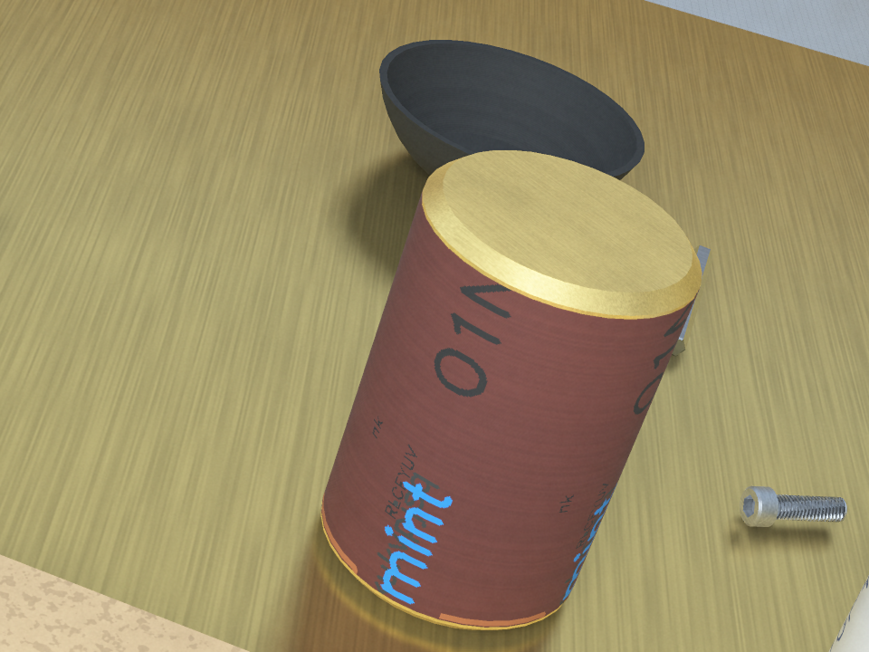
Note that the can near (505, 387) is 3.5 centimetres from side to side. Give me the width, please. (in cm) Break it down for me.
Physical size = 3.5 cm (your figure)
No estimate is needed, so the answer is 3.5 cm.
